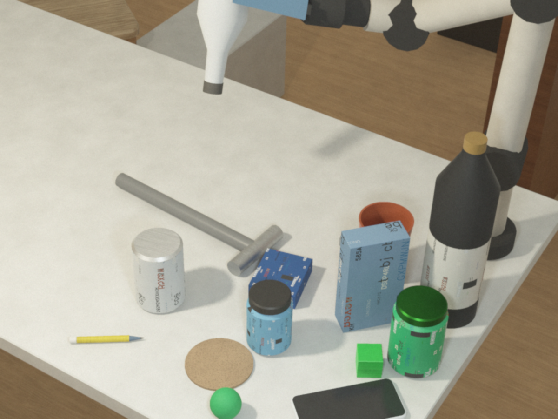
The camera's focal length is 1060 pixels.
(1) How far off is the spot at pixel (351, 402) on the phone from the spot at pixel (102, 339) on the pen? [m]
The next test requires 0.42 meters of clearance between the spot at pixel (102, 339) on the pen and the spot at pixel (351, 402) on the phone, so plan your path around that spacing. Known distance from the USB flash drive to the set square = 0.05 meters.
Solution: about 0.37 meters
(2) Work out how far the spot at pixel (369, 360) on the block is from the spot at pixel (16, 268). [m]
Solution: about 0.57 meters
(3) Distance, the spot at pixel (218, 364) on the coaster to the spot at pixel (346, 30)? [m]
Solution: about 2.73 meters
